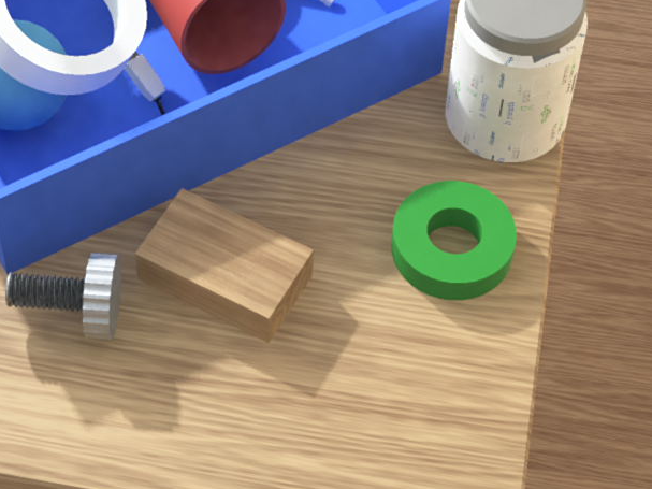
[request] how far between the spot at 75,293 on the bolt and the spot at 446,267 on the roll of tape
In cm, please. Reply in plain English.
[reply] In the real scene, the spot at 75,293 on the bolt and the spot at 446,267 on the roll of tape are separated by 21 centimetres, point to point.
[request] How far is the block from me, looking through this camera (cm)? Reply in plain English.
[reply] In camera coordinates, the block has a depth of 104 centimetres.
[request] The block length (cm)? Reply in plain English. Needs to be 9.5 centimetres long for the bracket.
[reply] The true length of the block, not its pixel size, is 9.1 centimetres.
